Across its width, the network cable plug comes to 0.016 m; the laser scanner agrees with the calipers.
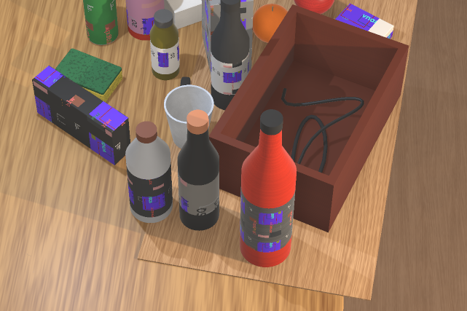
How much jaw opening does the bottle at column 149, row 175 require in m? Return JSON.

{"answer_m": 0.06}

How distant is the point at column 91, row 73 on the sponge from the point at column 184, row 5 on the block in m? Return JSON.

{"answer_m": 0.2}

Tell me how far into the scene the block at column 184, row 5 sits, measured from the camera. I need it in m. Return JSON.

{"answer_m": 2.18}

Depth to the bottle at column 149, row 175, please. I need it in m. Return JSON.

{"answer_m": 1.85}

